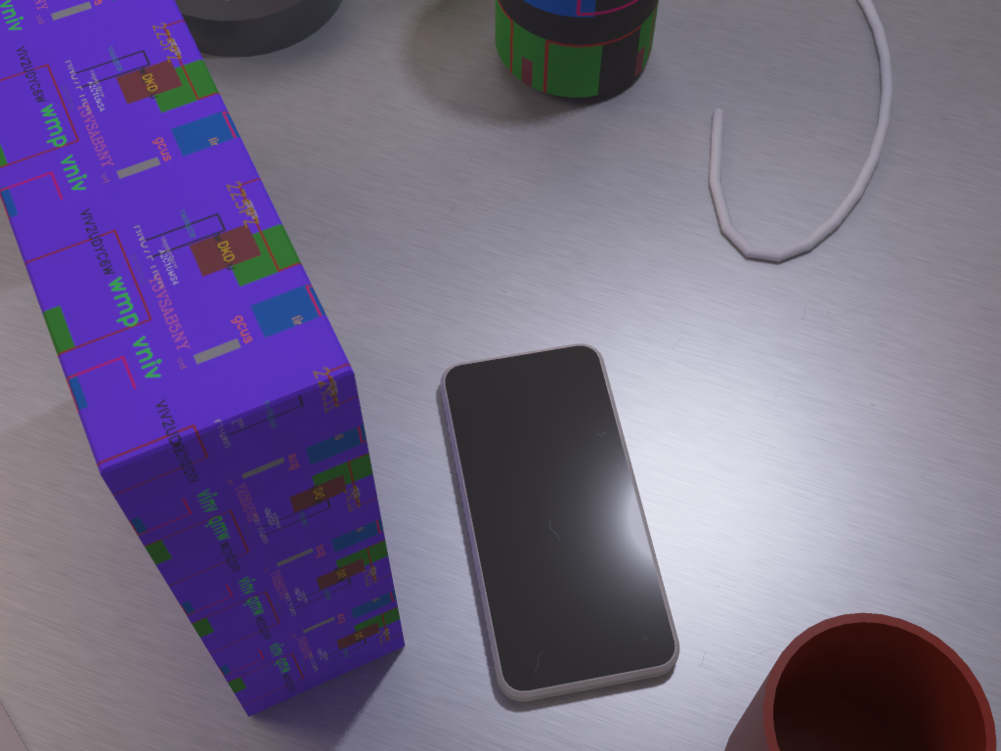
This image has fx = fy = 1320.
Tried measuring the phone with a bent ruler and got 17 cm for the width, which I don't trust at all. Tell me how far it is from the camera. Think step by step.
Real size ≈ 6.7 cm
Opposite edges: (469, 537), (641, 503)
Apparent size = √((641 − 469)² + (537 − 503)²) = 175 px
Depth = focal length × real size / apparent size = 1320 × 6.7 / 175 = 50.5 cm
